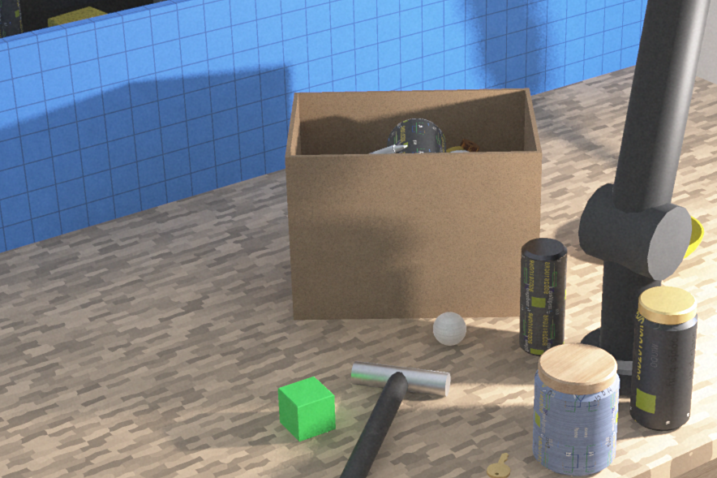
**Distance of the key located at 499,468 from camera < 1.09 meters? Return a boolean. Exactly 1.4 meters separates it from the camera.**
False

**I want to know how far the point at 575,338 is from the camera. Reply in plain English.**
The z-distance from the camera to the point at 575,338 is 1.6 meters.

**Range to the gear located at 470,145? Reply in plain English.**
The camera sees the gear located at 470,145 at a depth of 1.68 meters.

